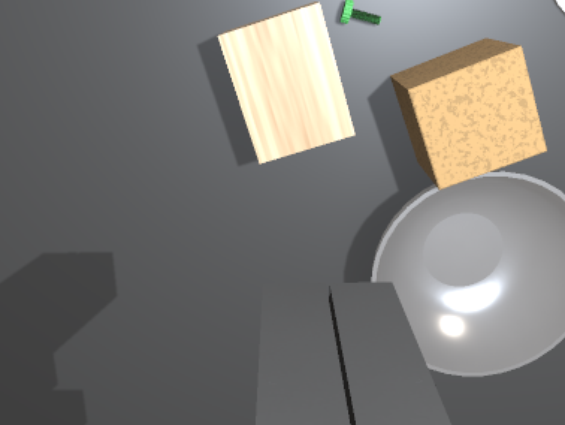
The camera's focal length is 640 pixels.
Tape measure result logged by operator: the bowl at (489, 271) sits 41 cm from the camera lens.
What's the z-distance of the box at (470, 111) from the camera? 32.1 cm
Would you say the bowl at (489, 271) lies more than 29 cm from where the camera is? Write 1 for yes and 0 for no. 1
